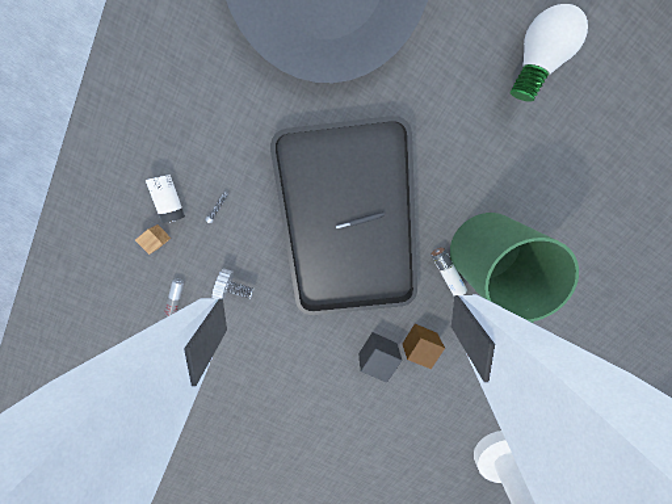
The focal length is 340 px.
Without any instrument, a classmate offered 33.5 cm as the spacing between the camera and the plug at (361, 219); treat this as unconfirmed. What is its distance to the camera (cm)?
39.8 cm or so.
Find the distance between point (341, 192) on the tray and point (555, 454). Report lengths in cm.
Approximately 34.5 cm.
